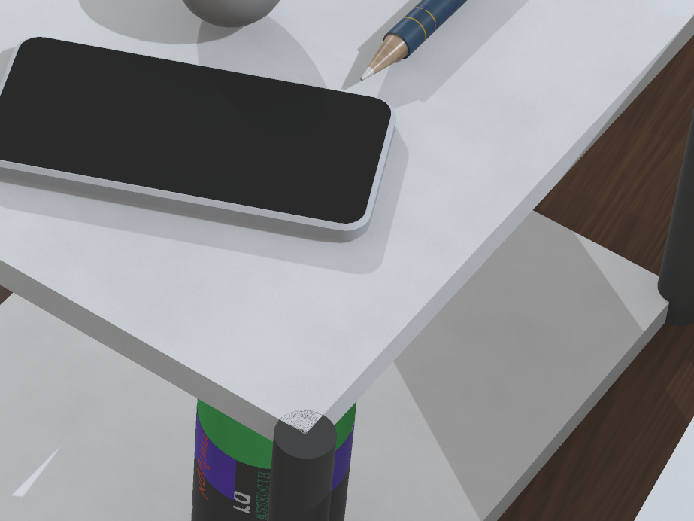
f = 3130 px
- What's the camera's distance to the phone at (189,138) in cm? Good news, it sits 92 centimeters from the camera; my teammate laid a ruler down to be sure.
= 92
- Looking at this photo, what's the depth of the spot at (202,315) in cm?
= 88.2
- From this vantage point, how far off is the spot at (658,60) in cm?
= 97.2
